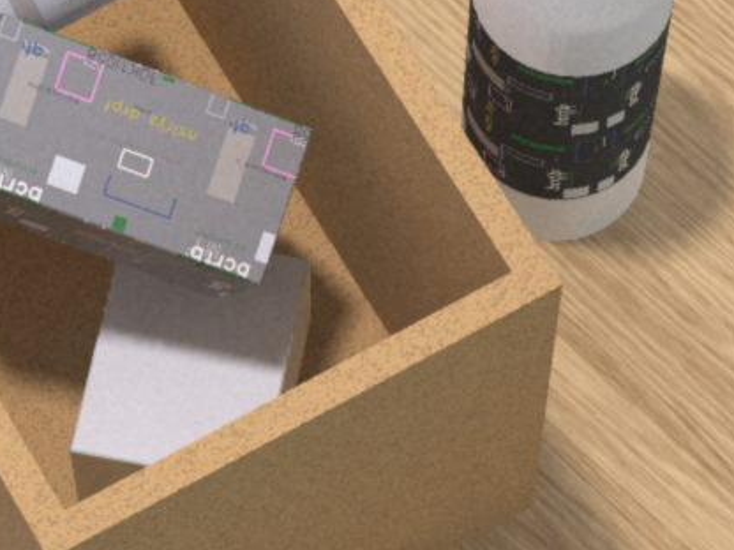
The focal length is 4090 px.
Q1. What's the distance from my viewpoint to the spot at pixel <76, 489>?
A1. ~1.6 m

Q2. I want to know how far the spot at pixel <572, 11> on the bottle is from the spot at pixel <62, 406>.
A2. ~0.3 m

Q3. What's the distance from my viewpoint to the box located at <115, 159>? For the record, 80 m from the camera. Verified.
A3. It looks closer to 1.5 m, so I'd double-check that 80 m.

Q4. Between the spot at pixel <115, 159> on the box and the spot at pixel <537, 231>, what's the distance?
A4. ~0.2 m

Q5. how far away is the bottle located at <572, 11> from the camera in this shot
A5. ~1.5 m

